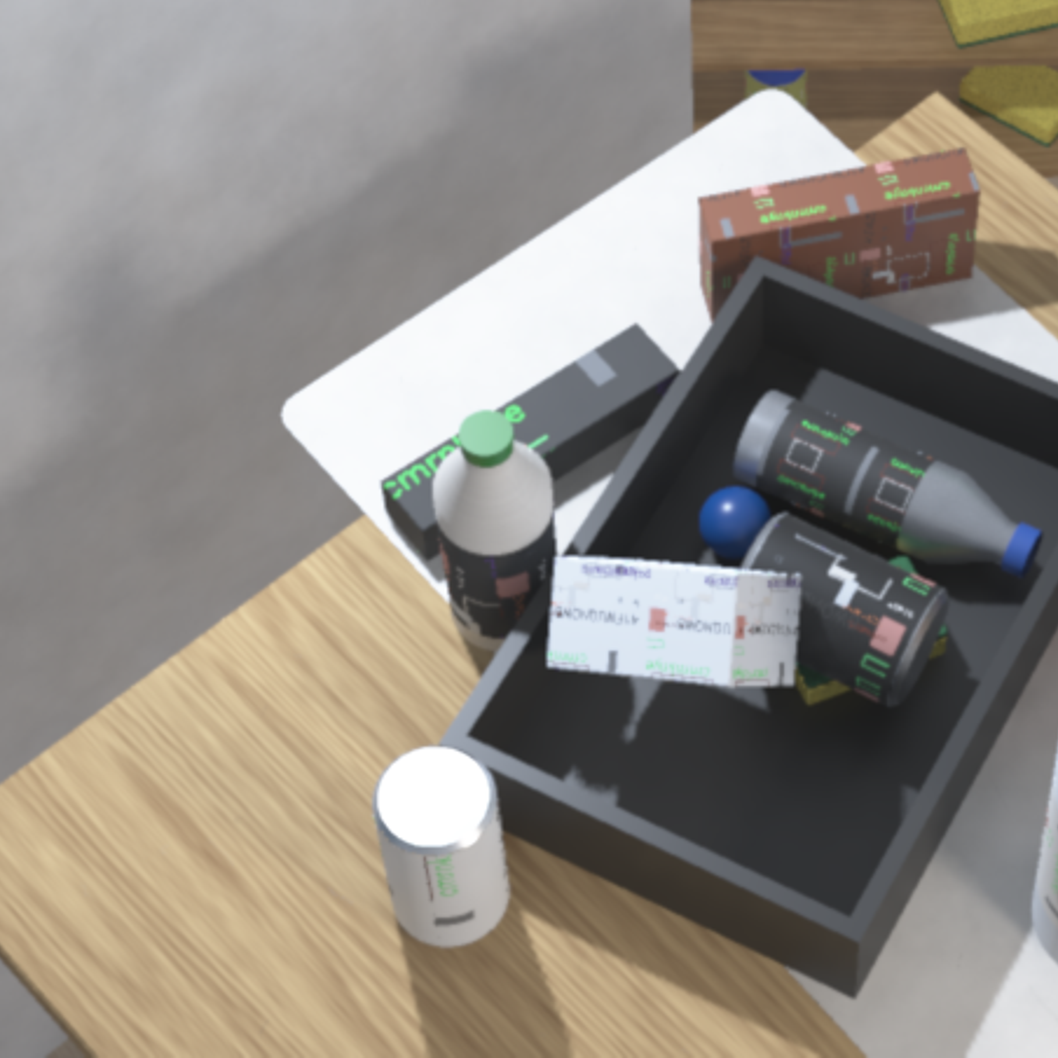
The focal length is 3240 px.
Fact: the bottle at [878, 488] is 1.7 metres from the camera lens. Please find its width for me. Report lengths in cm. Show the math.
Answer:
Distance from the camera ≈ 170.0 cm (from the question)
Edges: (870, 537), (909, 449)
Size in pixels = √((909 − 870)² + (537 − 449)²) = 96 px
True size = distance from the camera × size in pixels / focal length = 170.0 × 96 / 3240 = 5.0 cm
